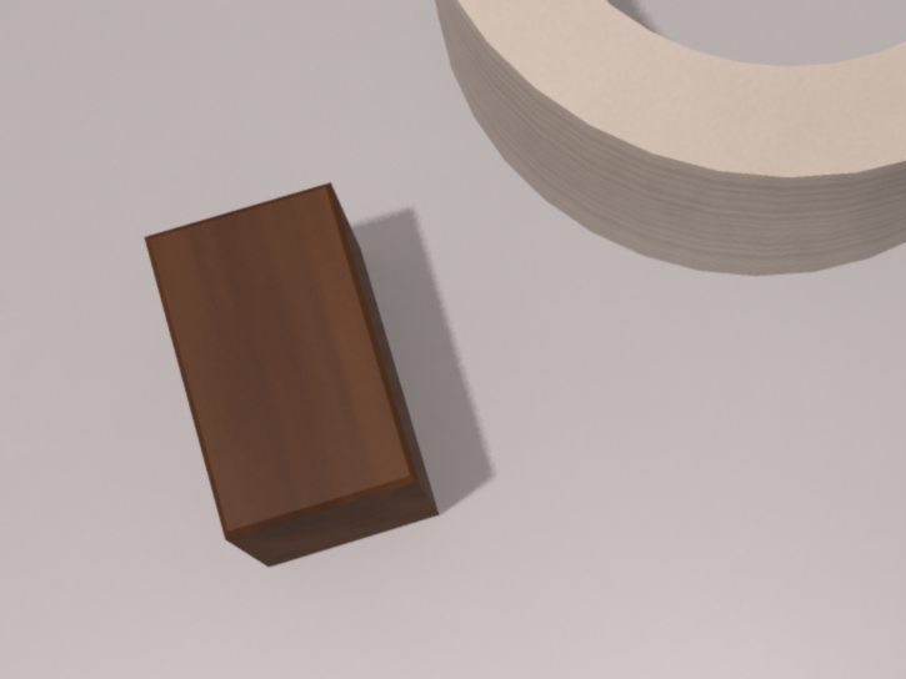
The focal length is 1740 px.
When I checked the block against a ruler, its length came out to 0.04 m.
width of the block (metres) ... 0.02
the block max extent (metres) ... 0.04
